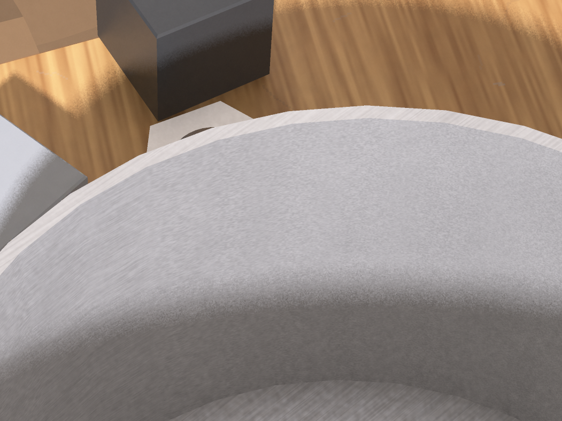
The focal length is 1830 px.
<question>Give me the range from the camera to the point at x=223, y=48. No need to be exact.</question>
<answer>Looks like 45 cm.</answer>
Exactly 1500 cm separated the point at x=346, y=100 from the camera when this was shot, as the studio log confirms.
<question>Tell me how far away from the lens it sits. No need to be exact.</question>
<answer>I think there's been a mix-up: it looks like 47 cm, not 1500 cm.</answer>
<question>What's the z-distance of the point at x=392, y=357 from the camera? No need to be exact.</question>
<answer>Depth: 40 cm.</answer>
